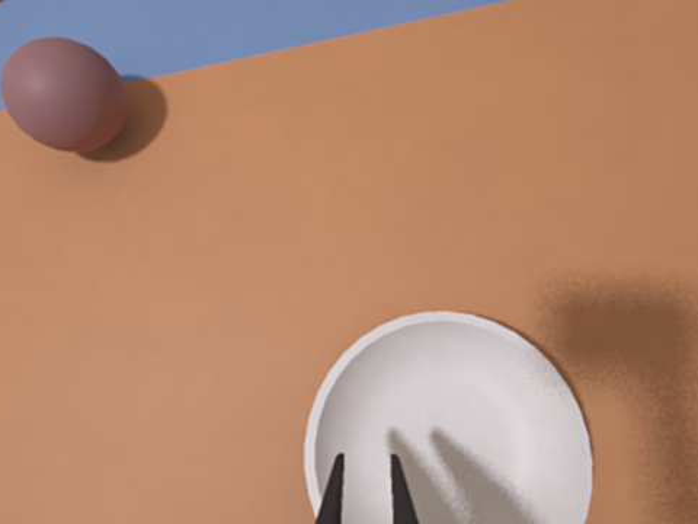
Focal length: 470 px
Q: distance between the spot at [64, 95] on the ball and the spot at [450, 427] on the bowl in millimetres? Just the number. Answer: 168
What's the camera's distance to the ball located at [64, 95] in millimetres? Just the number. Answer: 160
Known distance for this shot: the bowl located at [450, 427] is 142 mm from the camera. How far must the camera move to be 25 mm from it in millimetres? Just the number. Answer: 117
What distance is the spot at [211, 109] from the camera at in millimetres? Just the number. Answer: 182
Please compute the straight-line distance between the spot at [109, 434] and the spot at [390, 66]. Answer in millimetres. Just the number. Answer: 162
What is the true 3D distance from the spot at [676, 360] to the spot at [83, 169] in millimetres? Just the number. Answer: 214
